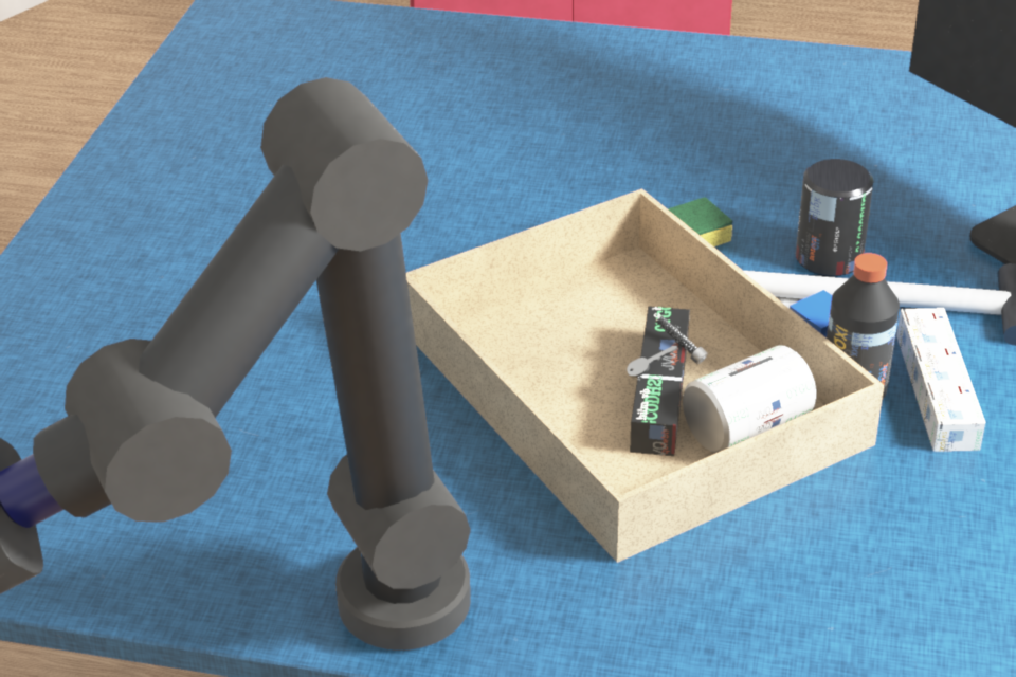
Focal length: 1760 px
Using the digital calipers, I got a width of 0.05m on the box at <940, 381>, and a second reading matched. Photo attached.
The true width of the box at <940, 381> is 0.05m.
